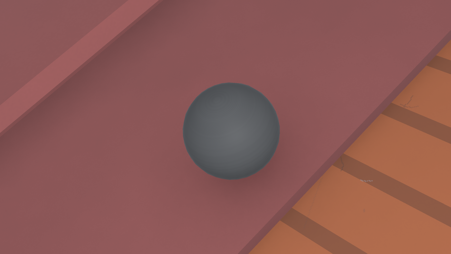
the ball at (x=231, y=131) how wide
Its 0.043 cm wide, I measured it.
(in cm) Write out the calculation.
0.043 cm can't be right, so I'll go by the picture.
Distance ≈ 26.8 cm
Edges: (196, 96), (265, 165)
Size in the image = √((265 - 196)² + (165 - 96)²) = 98 px
Focal length ≈ 610 px
Real size = distance · size in the image / focal length = 26.8 · 98 / 610 = 4.3 cm
